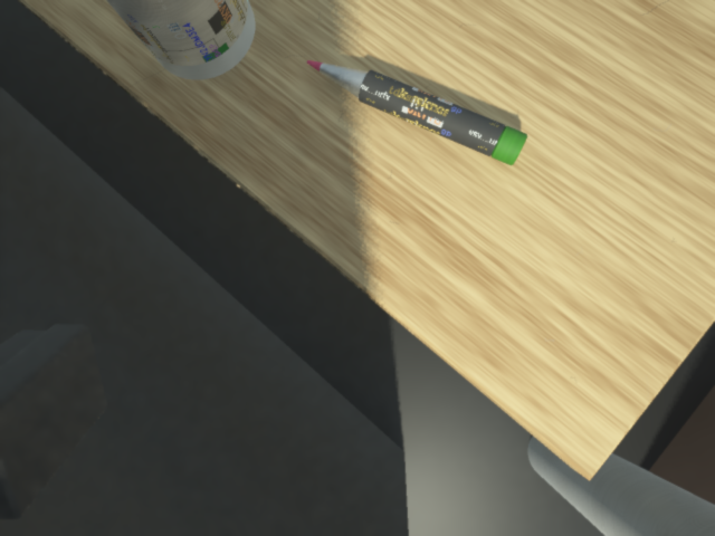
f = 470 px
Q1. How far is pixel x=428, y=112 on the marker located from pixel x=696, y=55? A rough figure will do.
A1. 0.16 m

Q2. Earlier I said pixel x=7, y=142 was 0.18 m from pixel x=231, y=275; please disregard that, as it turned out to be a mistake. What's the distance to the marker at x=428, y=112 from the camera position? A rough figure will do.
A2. 0.26 m

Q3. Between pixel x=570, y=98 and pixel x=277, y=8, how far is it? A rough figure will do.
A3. 0.19 m

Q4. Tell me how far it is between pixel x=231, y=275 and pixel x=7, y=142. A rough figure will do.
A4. 0.4 m

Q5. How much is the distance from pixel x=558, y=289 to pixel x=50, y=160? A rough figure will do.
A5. 0.8 m

